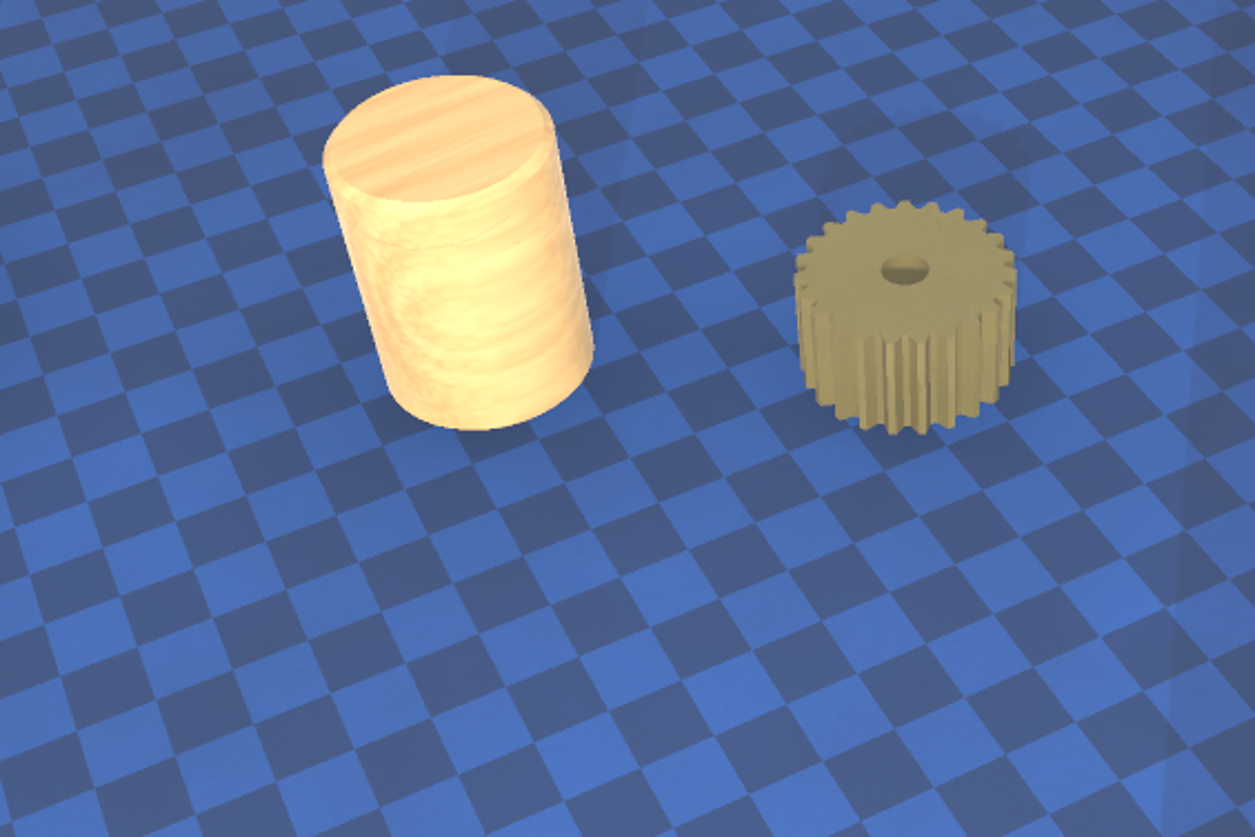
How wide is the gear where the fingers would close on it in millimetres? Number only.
35
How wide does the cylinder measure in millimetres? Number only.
34
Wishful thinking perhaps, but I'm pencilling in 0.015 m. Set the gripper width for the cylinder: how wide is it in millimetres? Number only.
34
